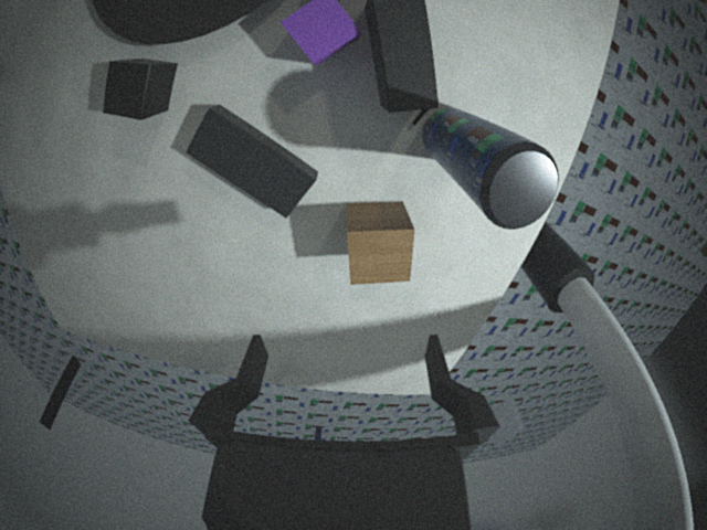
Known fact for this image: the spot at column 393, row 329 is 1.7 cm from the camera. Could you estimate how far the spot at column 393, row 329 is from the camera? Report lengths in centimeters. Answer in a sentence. That 1.7 cm doesn't fit this picture. I'd estimate 39.8 cm.
